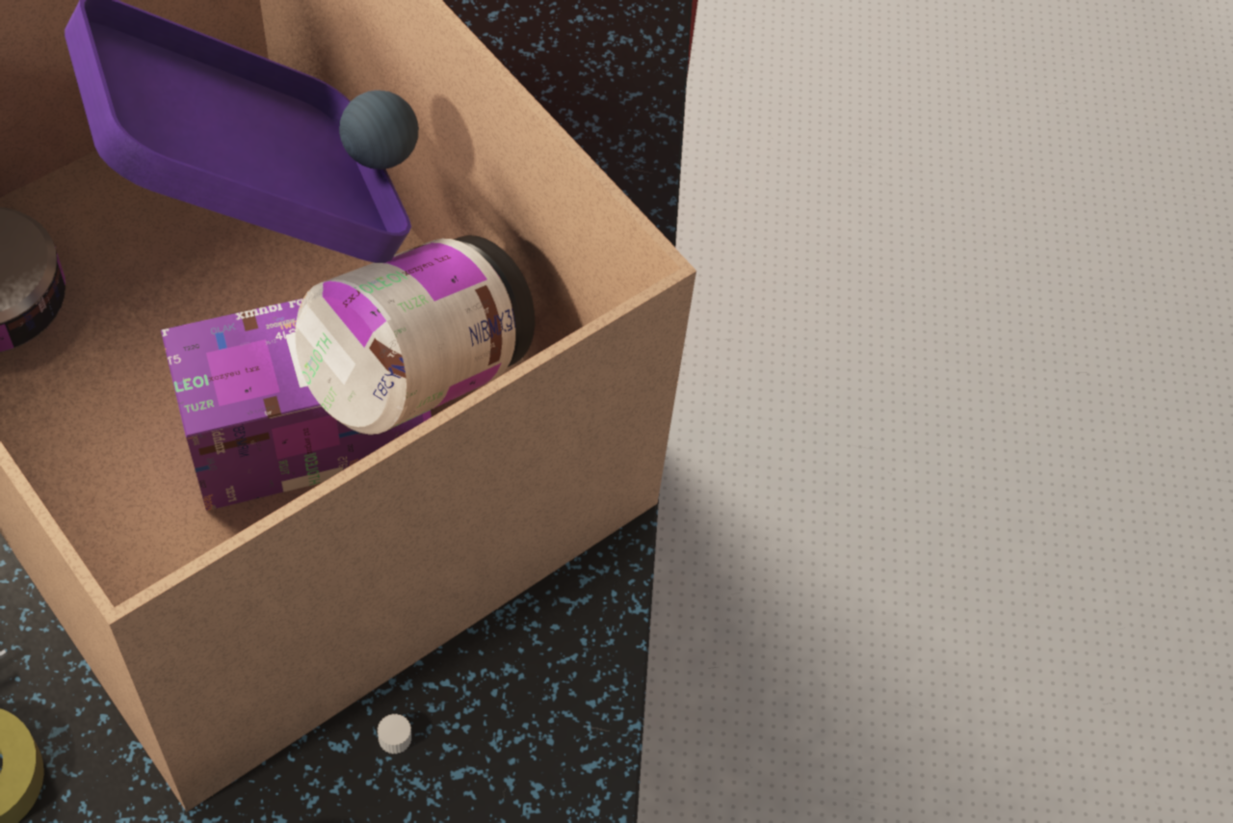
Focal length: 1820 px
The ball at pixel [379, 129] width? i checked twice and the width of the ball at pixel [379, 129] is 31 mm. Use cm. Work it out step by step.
Real size = 3.1 cm (given)
No estimate is needed, so the answer is 3.1 cm.
